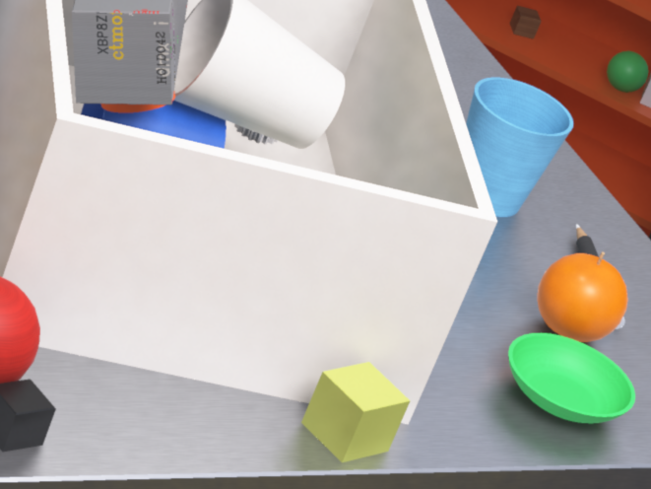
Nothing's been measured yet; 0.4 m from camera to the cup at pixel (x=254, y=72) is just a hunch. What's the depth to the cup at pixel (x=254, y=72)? 2 m
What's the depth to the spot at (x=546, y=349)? 2.1 m
